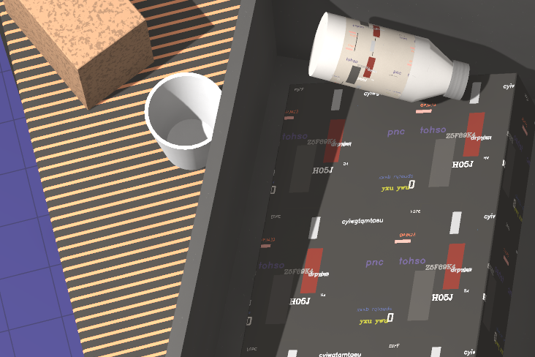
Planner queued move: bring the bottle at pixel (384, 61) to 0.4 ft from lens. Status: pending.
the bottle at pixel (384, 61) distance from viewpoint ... 8.3 ft
